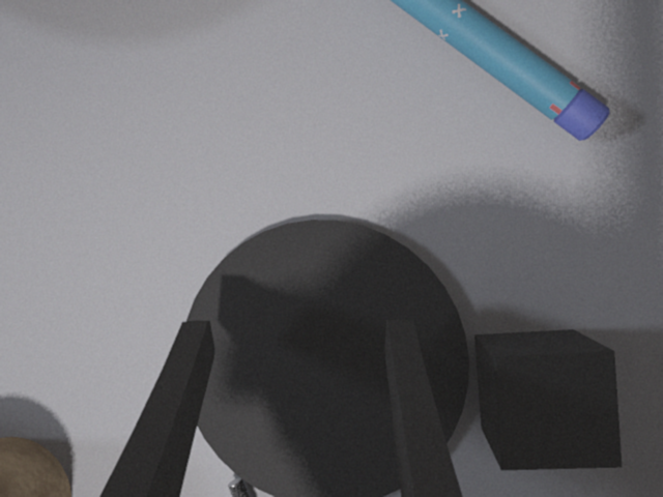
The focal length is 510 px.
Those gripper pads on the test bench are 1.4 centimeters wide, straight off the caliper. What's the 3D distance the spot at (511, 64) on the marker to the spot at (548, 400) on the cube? Approximately 8.9 centimeters
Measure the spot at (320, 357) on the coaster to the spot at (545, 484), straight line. Approximately 7.7 centimeters
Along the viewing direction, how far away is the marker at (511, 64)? Approximately 13.9 centimeters
